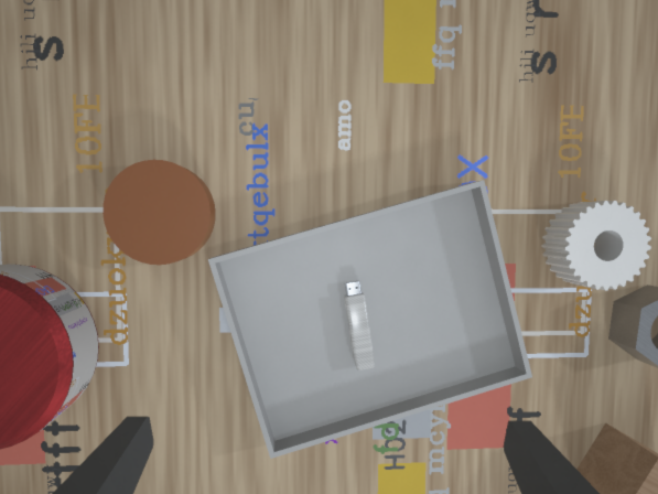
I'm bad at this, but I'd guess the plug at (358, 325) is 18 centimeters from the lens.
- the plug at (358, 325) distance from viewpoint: 22.8 centimeters.
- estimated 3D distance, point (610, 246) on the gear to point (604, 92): 8.6 centimeters.
